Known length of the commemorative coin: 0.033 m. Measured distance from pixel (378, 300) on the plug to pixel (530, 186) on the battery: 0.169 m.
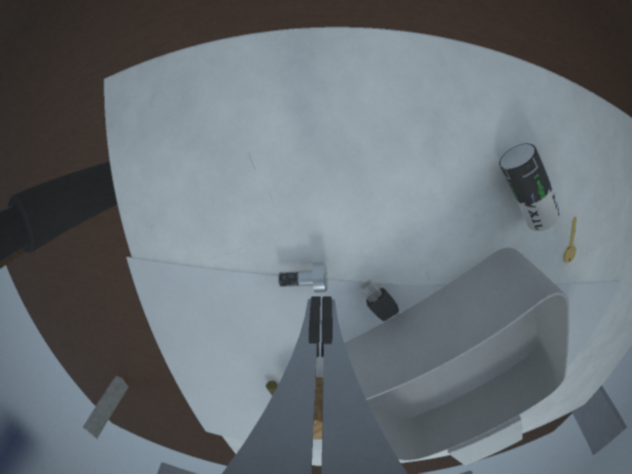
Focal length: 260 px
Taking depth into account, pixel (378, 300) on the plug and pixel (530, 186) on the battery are 0.169 m apart.
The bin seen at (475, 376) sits 0.295 m from the camera.
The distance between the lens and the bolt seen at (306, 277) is 0.222 m.
